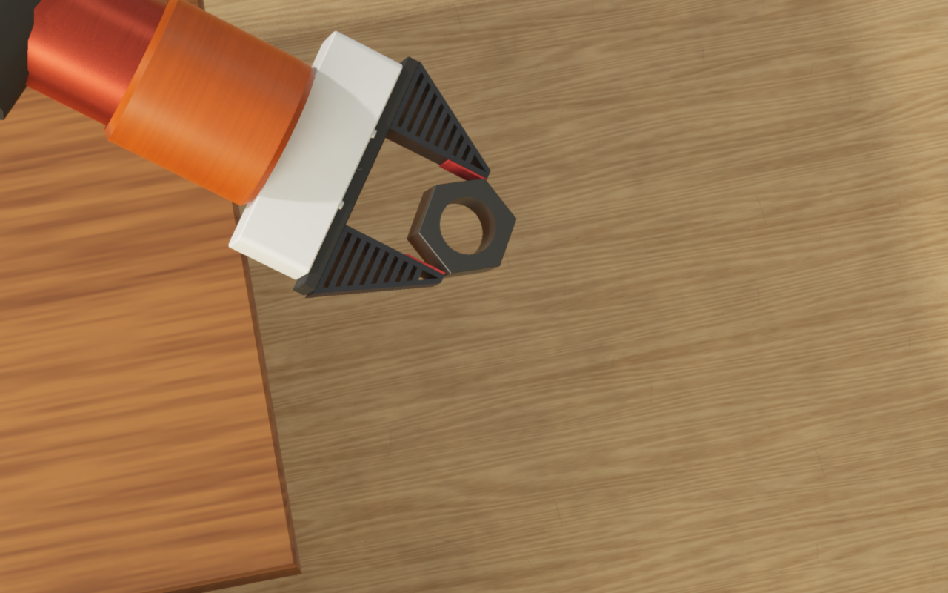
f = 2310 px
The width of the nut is 42 mm.
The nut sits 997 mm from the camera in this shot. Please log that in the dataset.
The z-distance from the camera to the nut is 997 mm.
